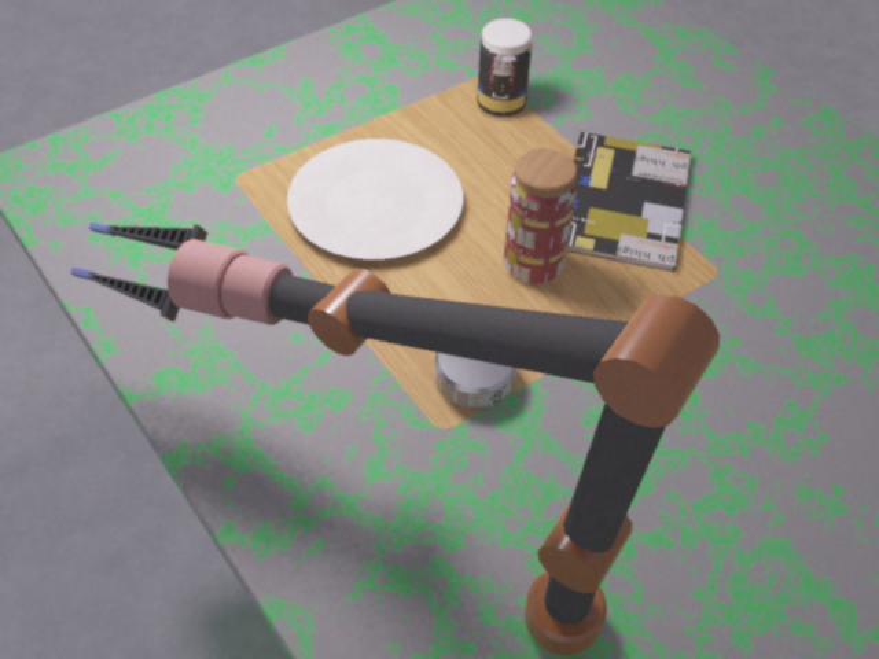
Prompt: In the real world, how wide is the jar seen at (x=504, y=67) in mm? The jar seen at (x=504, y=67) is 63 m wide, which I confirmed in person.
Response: Roughly 63 mm. The 63 m figure must have the wrong number or unit.

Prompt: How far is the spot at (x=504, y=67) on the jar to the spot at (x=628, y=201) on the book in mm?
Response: 234 mm

